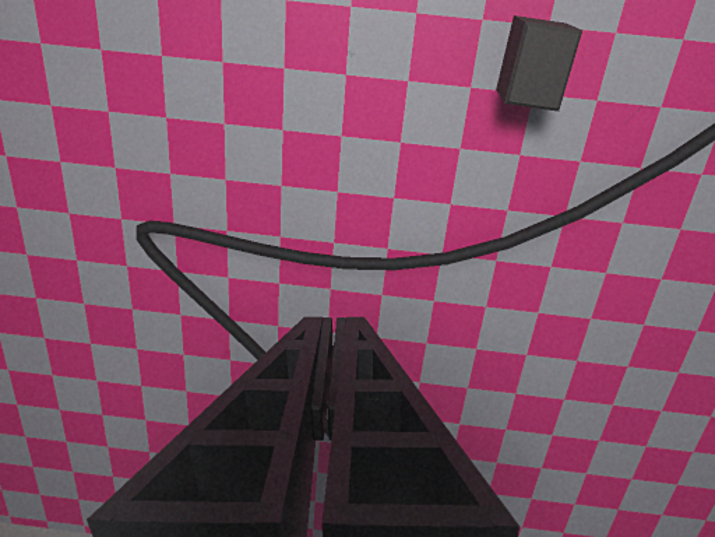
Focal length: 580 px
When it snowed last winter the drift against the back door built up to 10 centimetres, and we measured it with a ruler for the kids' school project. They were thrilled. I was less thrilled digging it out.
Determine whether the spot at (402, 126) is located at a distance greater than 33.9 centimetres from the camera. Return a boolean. False
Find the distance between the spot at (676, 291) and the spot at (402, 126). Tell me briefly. I get 14.5 centimetres.
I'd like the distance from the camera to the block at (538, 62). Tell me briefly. About 19.7 centimetres.
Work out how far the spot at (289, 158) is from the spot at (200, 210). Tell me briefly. About 4.9 centimetres.
